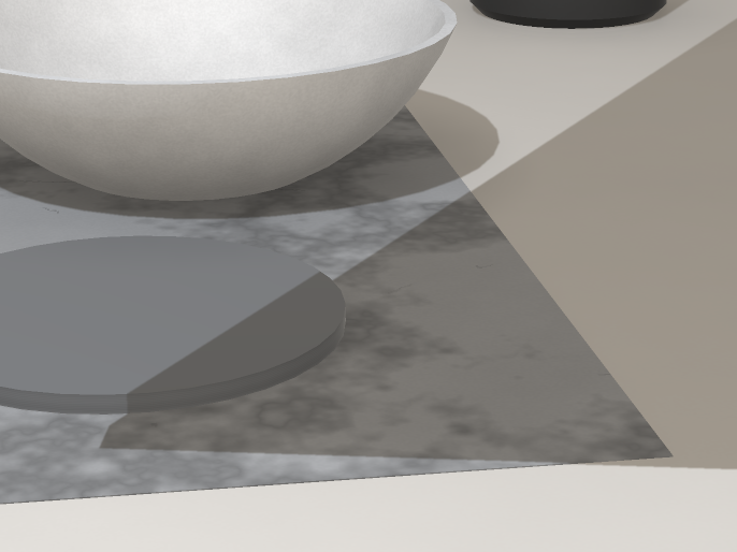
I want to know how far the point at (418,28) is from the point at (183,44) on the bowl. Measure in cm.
7.8

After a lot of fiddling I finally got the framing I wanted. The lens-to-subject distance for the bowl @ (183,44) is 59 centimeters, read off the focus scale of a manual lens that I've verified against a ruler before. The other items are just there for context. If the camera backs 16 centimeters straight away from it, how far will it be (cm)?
75

